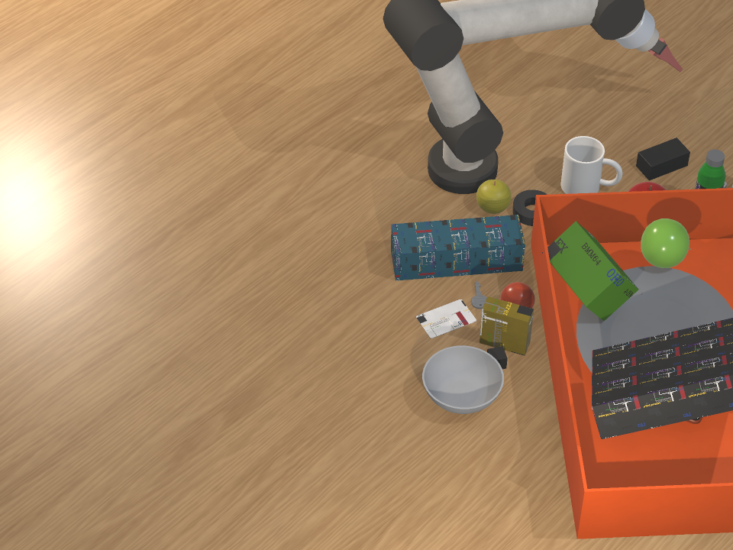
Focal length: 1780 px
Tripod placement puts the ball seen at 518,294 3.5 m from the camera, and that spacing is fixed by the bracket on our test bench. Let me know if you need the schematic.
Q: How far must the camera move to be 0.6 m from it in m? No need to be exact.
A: 2.9 m
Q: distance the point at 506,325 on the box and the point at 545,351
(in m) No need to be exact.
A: Around 0.1 m
